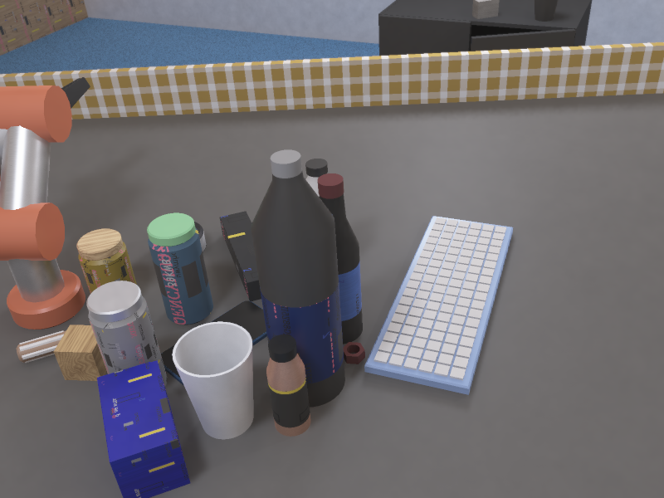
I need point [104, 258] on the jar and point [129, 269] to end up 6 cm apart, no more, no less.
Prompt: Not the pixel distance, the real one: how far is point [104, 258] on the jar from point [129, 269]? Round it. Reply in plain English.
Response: Estimated: 5 cm.

